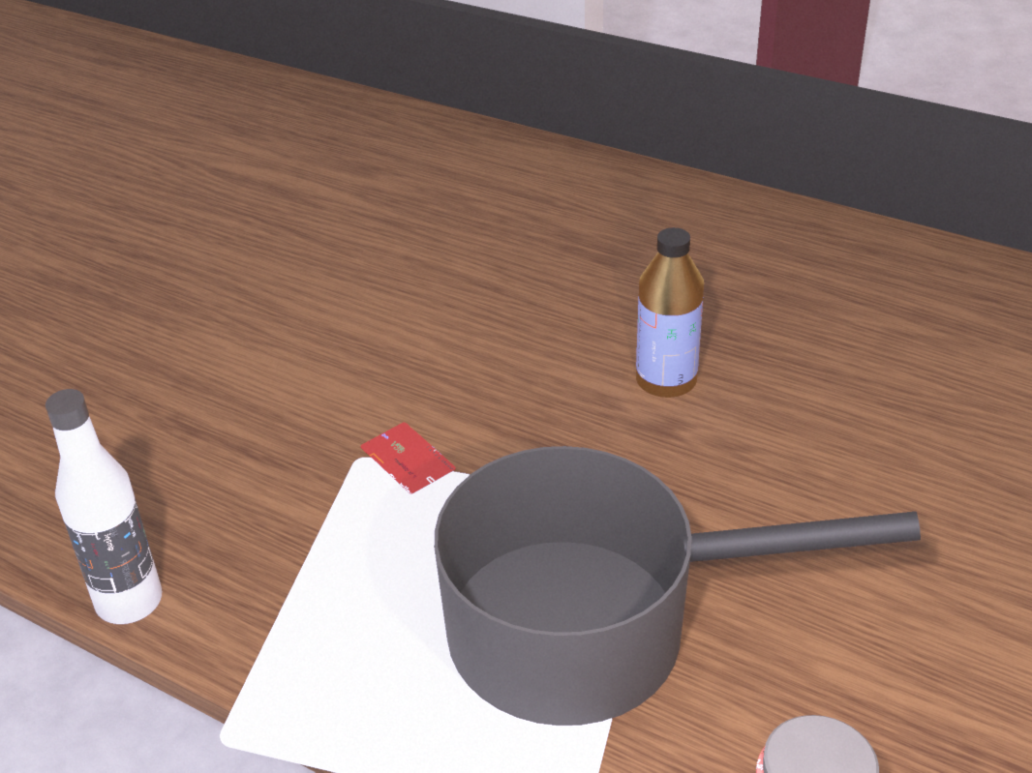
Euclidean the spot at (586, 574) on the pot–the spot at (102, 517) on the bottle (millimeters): 411
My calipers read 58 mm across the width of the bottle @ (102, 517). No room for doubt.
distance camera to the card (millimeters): 1333
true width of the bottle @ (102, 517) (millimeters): 58
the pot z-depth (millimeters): 1202
